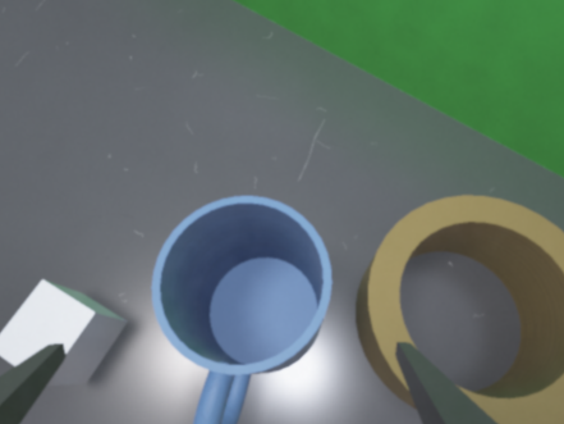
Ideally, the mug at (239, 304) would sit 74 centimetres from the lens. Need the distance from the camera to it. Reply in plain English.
Maybe 21.3 centimetres.
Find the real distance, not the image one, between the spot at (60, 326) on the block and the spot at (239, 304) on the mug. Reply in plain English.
Straight line: 8.8 centimetres.
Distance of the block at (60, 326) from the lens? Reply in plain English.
Somewhere near 18.2 centimetres.
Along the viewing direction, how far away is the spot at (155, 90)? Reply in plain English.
Its depth is about 28.1 centimetres.
